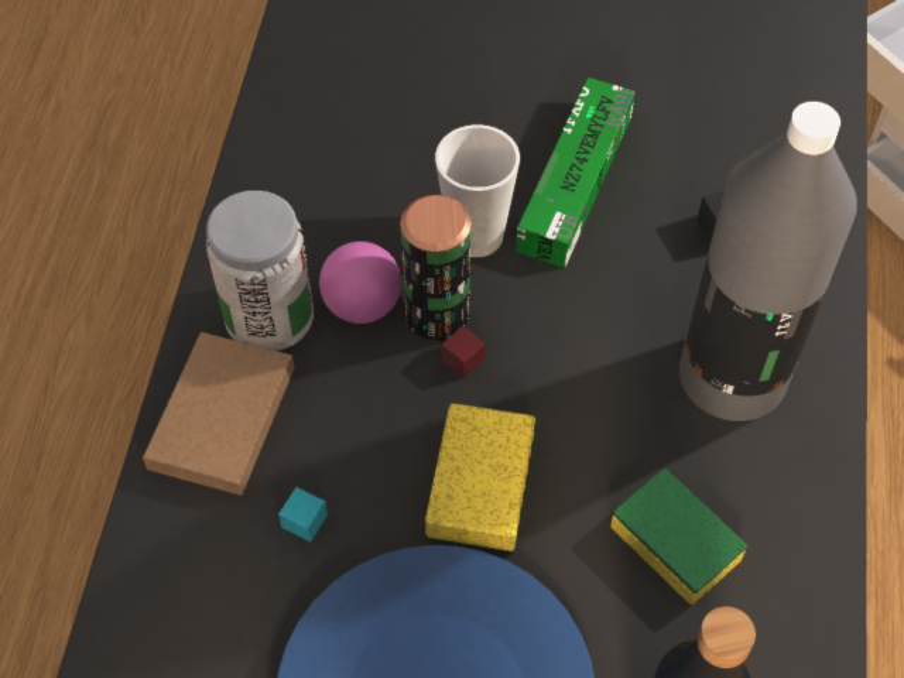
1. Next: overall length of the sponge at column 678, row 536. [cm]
8.8 centimeters
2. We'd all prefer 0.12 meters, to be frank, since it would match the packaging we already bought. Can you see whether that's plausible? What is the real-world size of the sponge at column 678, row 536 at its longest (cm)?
8.8 centimeters
